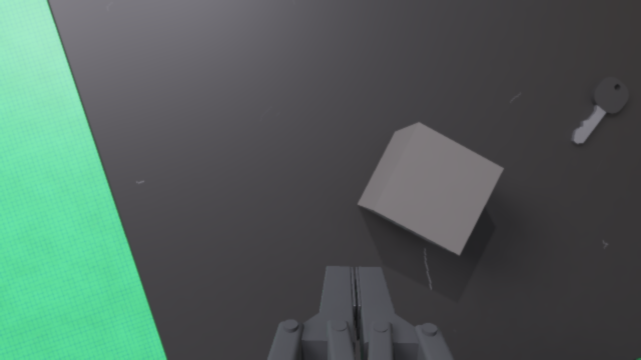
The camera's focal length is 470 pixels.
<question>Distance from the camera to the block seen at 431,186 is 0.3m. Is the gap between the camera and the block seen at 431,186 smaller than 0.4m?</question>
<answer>yep</answer>
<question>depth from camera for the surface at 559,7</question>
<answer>0.37m</answer>
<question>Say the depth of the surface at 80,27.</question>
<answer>0.34m</answer>
